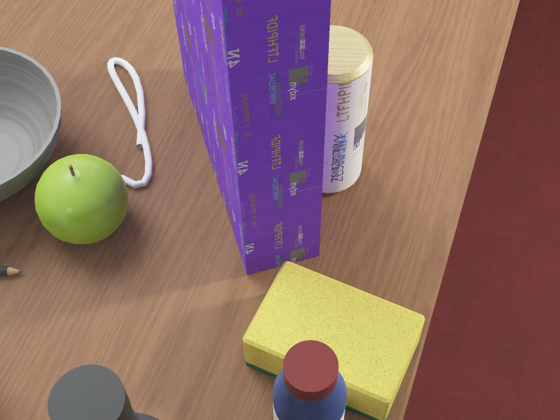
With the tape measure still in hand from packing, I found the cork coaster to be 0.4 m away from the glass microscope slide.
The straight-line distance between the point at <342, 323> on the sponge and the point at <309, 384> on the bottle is 0.114 m.
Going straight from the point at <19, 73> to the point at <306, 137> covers 0.29 m.
